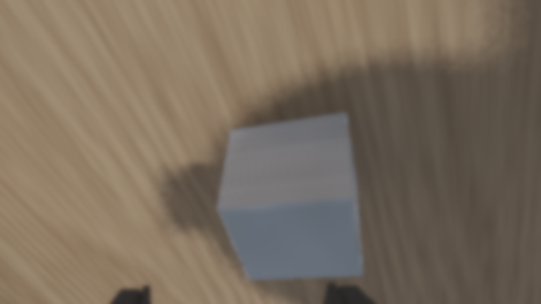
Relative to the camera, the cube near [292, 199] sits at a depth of 4 inches.
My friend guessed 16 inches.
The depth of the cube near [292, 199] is 4 inches.
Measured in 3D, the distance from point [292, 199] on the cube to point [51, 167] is 3.1 inches.
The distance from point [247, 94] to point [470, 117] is 2 inches.
